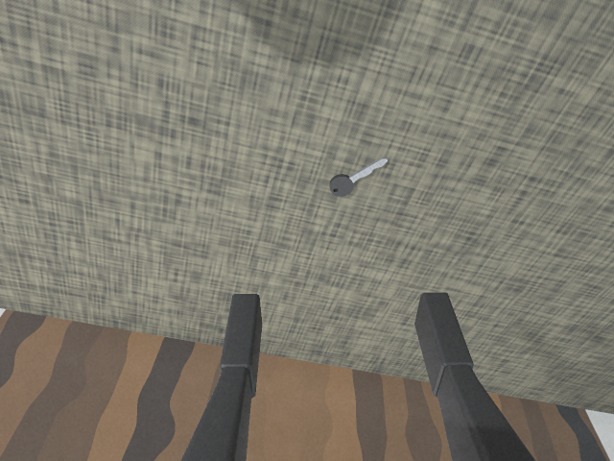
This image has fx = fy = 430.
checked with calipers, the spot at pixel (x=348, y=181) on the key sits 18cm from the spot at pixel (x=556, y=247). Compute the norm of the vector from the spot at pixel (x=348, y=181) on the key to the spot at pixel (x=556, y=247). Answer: The stated value is 18cm.
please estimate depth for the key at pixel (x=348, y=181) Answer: It's 30.2cm away.
